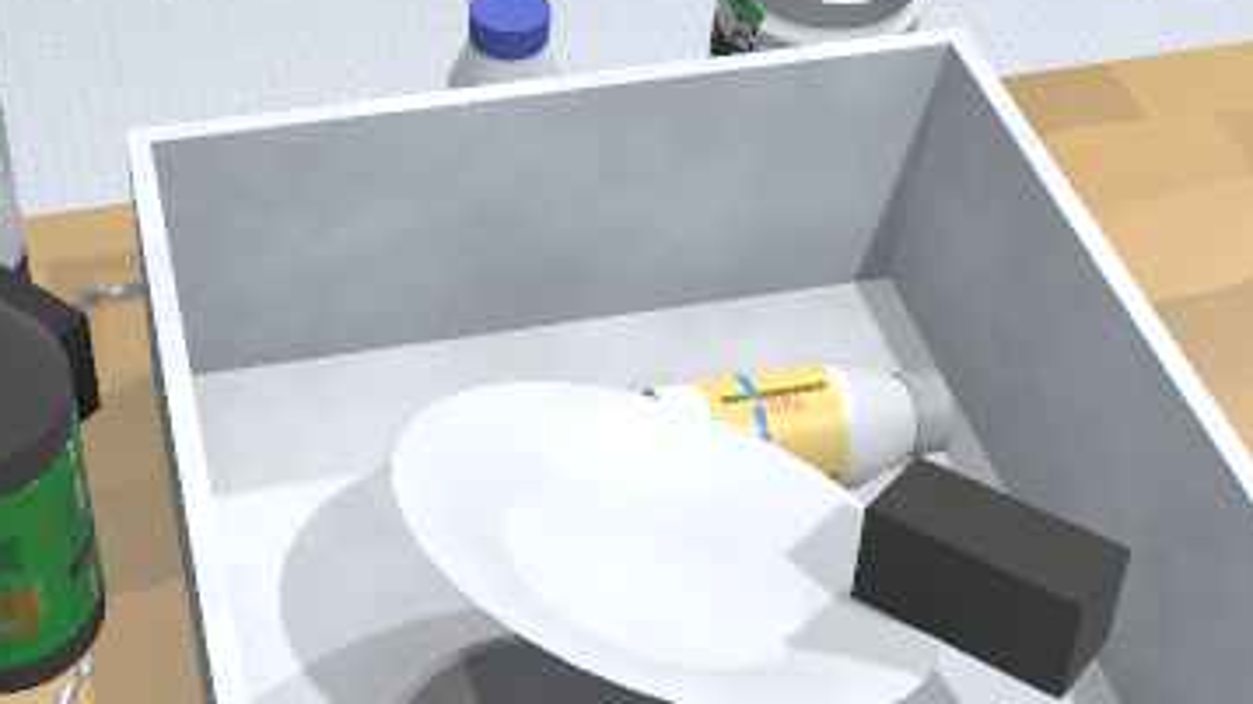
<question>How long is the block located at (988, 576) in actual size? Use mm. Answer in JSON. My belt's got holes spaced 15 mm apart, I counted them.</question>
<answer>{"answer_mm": 70}</answer>
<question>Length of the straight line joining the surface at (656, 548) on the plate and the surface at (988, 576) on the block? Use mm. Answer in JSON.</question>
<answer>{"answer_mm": 99}</answer>
